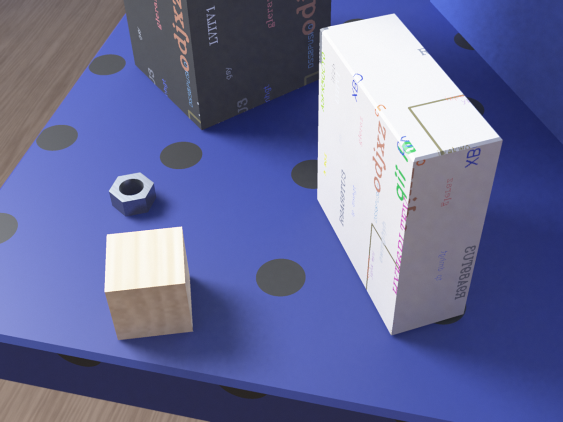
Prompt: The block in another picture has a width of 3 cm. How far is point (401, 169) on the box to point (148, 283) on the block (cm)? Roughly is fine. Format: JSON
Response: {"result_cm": 9}

